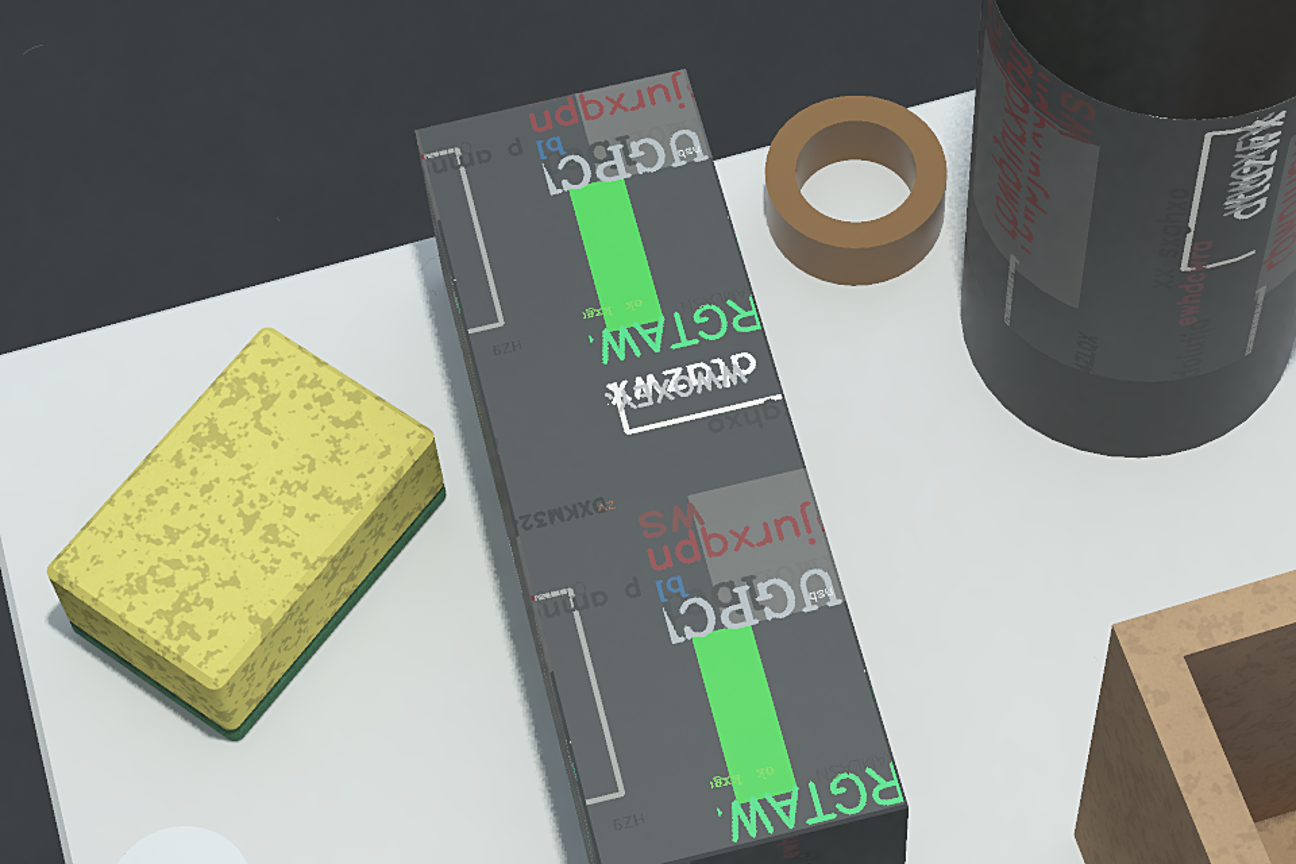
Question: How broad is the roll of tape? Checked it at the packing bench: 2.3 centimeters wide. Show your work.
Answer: Actual size ≈ 2.3 cm (as stated)
Answer: 2.3 cm
